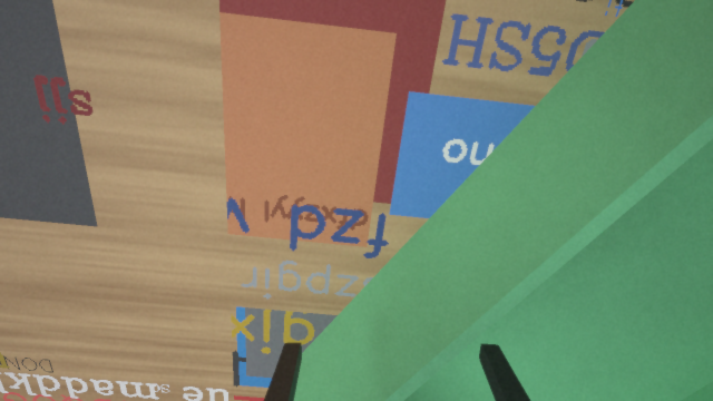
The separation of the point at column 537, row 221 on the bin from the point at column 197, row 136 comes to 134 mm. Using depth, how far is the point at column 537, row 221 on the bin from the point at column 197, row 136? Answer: 134 mm.
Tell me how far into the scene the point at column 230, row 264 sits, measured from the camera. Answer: Approx. 182 mm.
